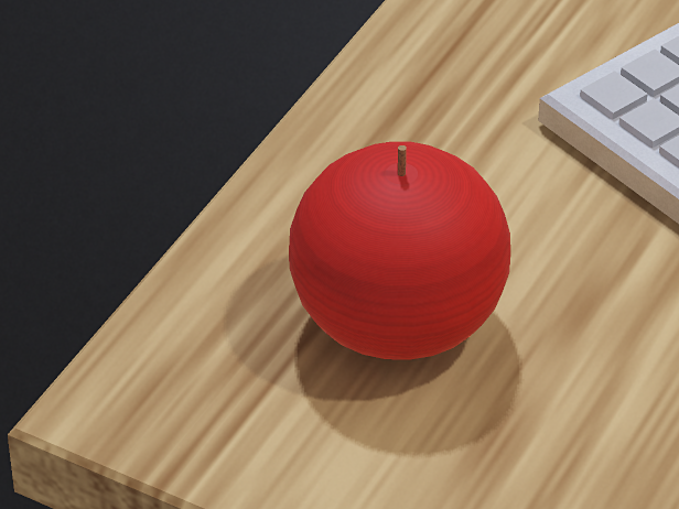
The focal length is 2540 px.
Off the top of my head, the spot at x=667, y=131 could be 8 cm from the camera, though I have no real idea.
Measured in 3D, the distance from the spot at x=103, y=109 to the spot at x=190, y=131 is 10 cm.
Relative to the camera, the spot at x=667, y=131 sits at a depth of 85 cm.
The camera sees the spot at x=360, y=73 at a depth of 90 cm.
